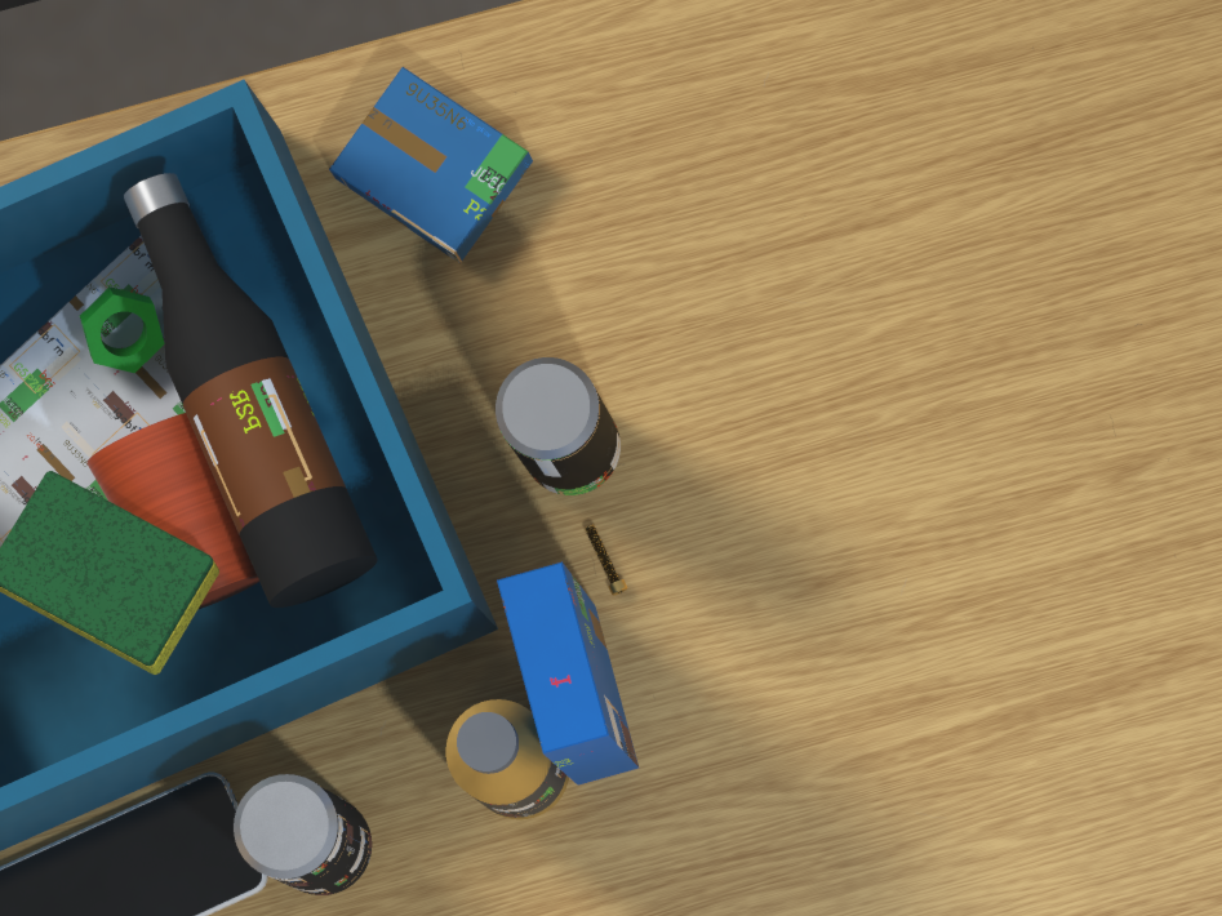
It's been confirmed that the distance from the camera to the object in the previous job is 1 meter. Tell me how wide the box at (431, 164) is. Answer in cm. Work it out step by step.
Depth ≈ 267.7 cm
Edges: (365, 120), (497, 210)
Span in pixels = sqrt((497 - 365)^2 + (210 - 120)^2) = 160 px
Focal length ≈ 4990 px
Actual span = depth * span in pixels / focal length = 267.7 * 160 / 4990 = 8.6 cm
